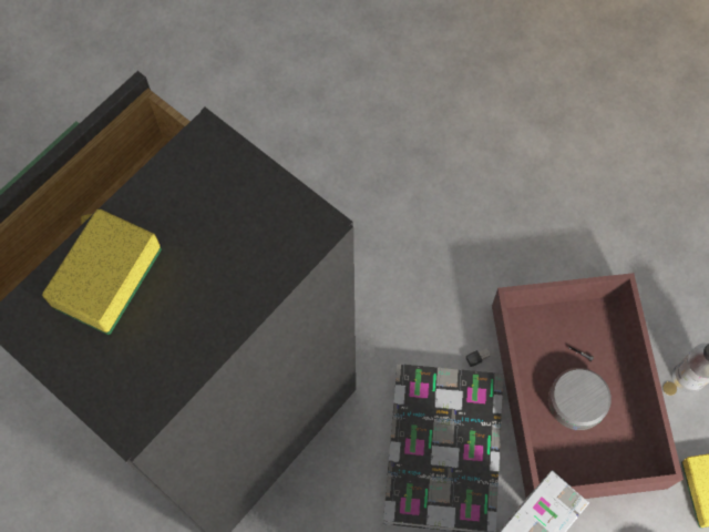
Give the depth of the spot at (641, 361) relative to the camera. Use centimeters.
143.9
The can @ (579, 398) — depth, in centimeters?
142.3
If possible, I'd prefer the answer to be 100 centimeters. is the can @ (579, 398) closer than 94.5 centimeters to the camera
no
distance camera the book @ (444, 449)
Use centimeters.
140.2
